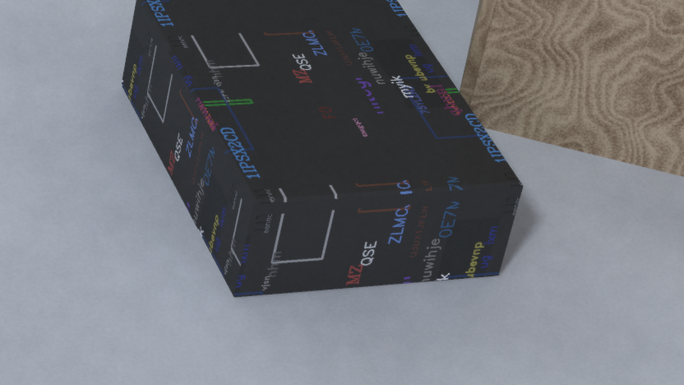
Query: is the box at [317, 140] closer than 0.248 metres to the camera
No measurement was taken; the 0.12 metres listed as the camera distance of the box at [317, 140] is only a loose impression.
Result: no
